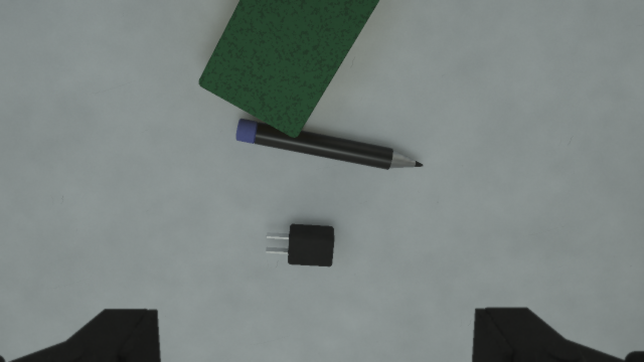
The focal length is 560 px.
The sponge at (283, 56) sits 34.7 centimetres from the camera.
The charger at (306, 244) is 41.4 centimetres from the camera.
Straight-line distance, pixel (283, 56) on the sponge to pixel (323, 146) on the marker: 7.4 centimetres.
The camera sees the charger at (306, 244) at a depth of 41.4 centimetres.
